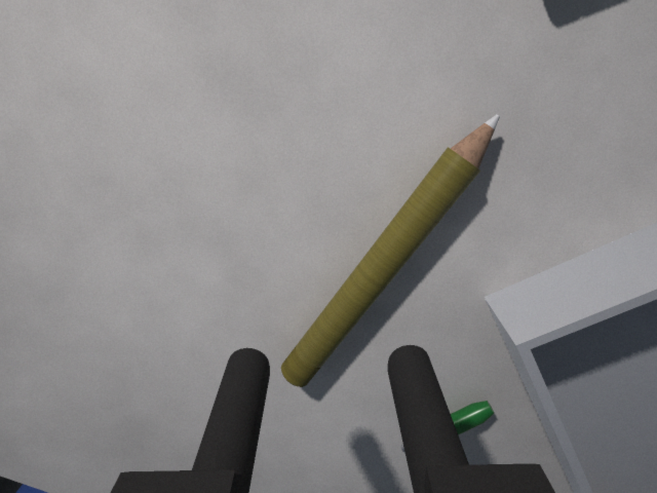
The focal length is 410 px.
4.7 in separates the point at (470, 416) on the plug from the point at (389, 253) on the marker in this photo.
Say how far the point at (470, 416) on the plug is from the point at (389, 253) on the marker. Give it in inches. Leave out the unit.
4.7
